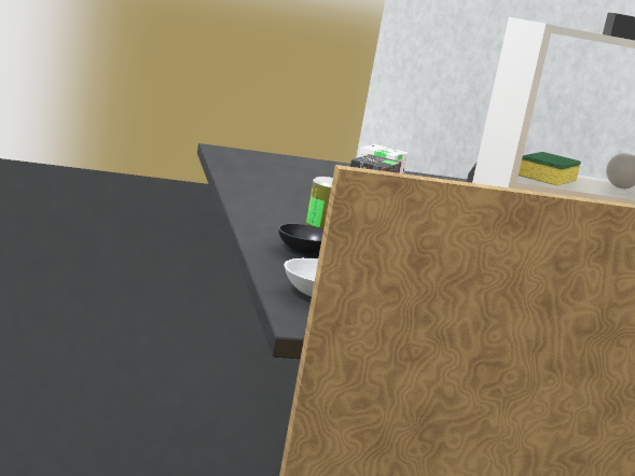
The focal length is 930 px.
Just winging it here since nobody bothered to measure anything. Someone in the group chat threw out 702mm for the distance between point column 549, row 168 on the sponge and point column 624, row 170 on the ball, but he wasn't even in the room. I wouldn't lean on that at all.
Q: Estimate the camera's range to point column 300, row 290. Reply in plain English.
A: Roughly 1428mm.
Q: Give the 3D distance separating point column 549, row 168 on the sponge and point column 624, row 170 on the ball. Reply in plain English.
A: approx 139mm
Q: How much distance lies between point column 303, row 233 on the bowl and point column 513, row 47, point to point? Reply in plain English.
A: 533mm or so.
